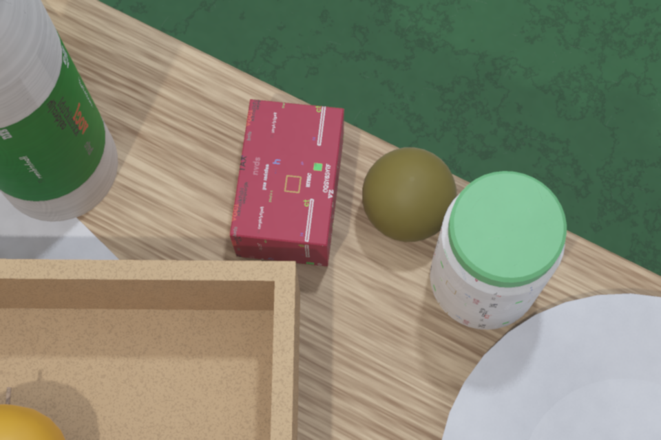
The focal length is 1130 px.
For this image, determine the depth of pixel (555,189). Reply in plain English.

I'd say 60 in.

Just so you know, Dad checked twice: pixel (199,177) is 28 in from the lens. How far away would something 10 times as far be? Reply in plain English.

That would be 280 in.

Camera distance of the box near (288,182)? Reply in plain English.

It's 26 in away.

